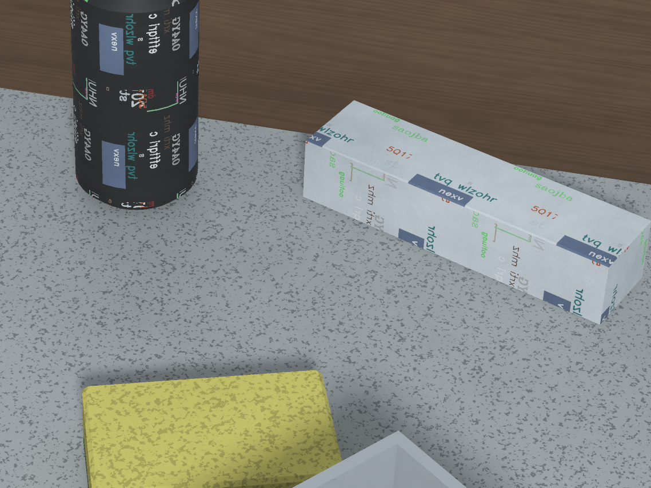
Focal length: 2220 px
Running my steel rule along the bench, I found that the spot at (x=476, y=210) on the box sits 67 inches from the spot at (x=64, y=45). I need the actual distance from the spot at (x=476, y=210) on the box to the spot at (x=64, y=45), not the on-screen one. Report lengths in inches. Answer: 67 inches
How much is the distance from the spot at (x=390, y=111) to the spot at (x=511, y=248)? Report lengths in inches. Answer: around 61.2 inches
